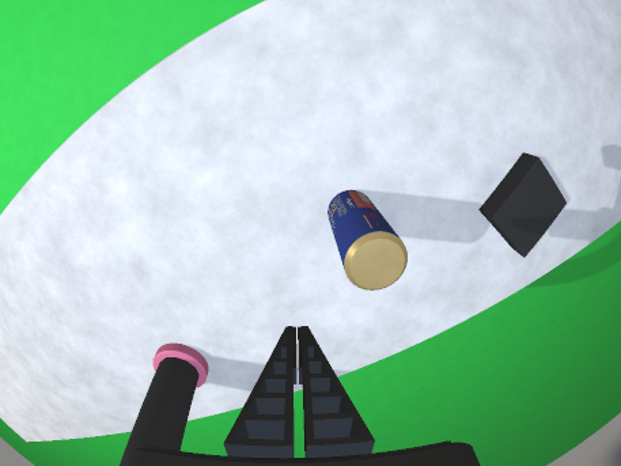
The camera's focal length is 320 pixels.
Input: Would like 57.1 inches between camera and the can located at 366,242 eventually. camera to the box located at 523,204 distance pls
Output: 13.5 inches.
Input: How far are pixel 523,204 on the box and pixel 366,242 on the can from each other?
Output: 10 inches.
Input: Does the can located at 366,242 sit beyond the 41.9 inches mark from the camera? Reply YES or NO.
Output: NO.
